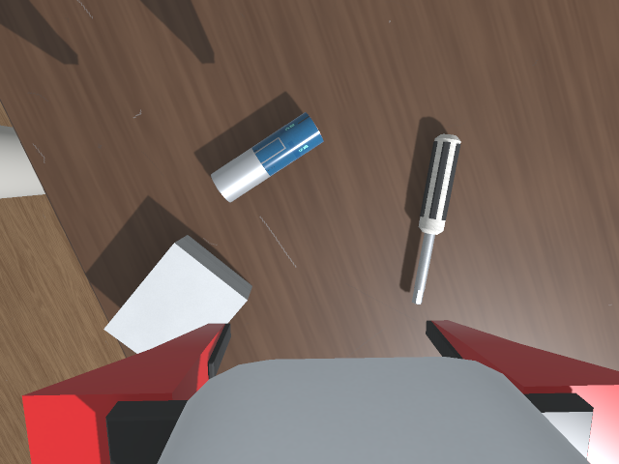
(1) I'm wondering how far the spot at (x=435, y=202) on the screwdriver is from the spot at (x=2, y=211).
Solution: 1067 millimetres
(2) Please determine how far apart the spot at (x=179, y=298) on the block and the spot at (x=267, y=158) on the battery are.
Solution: 99 millimetres
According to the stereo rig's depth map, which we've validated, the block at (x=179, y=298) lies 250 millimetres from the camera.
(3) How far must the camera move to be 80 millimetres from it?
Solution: 170 millimetres
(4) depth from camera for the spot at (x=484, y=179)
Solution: 277 millimetres
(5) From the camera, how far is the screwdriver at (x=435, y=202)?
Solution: 260 millimetres
